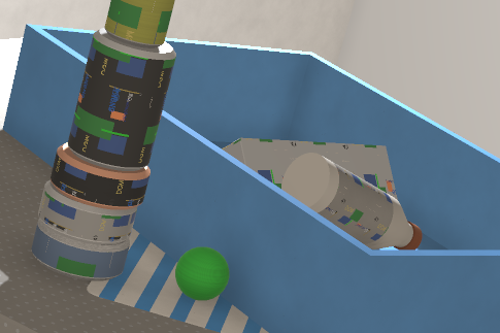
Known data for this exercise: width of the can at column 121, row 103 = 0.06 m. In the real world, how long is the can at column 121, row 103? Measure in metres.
0.09 m.
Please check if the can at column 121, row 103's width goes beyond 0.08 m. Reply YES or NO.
NO.
